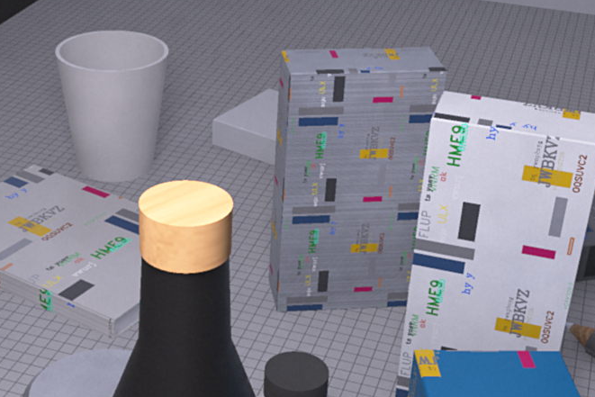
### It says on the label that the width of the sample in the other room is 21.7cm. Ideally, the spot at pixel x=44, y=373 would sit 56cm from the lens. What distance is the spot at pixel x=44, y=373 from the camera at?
Roughly 58.2cm

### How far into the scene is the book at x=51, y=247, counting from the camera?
Roughly 73.1cm

